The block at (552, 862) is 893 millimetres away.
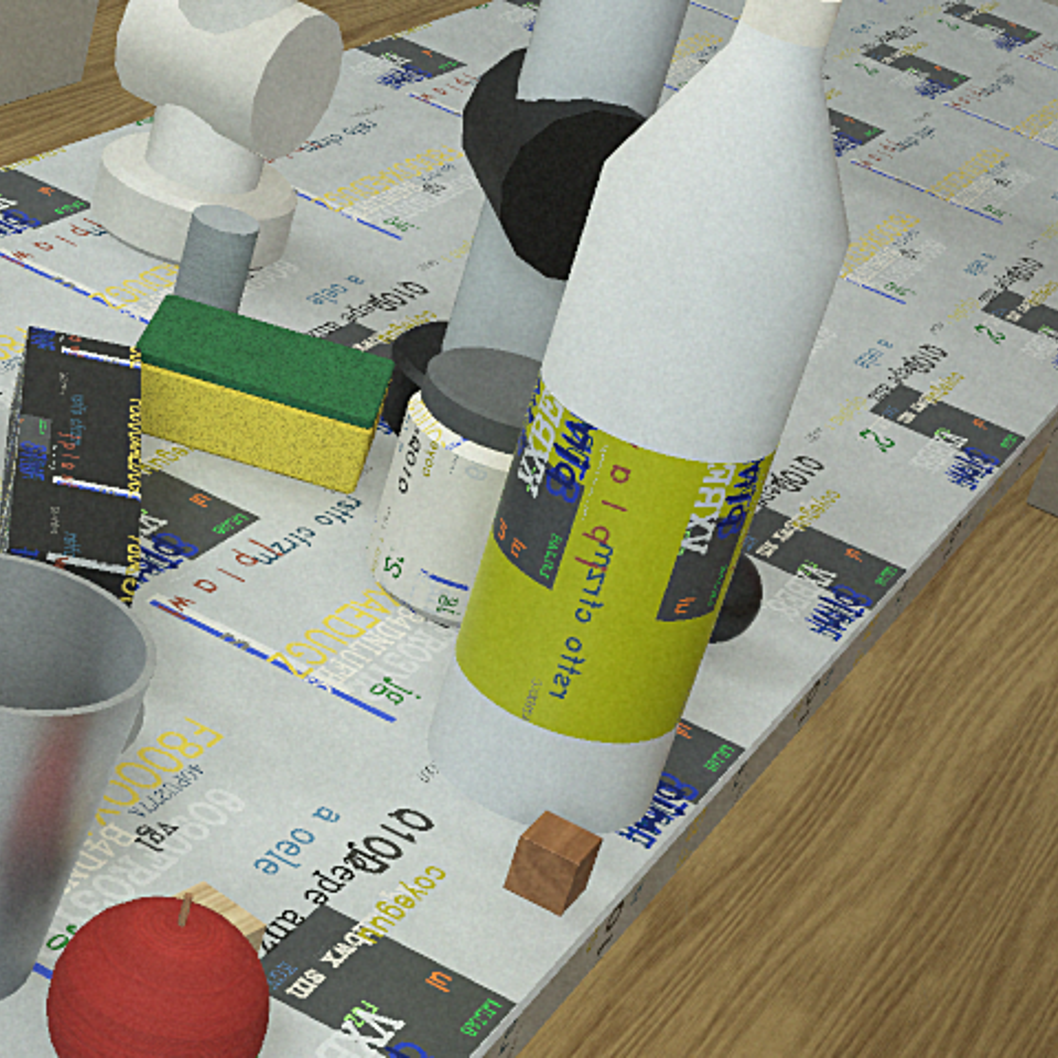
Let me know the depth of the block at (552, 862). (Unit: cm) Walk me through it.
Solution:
Distance from the camera ≈ 89.3 cm (your figure)
No estimate is needed, so the answer is 89.3 cm.
